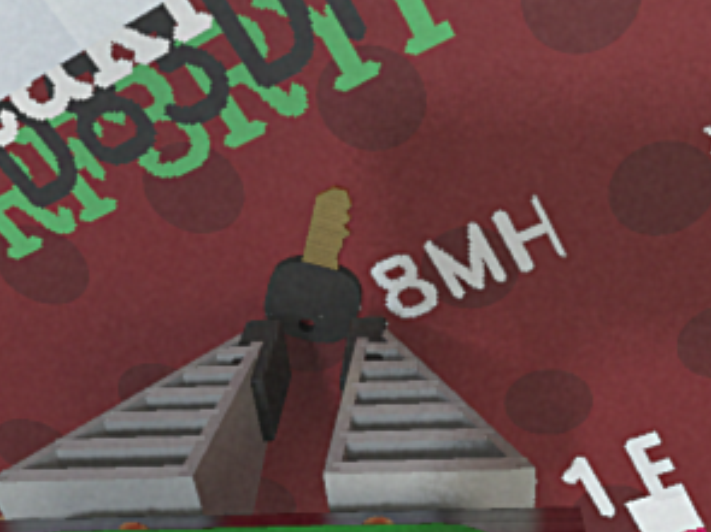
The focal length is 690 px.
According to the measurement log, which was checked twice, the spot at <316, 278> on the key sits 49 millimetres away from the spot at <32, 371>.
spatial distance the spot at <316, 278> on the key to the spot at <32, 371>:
49 millimetres
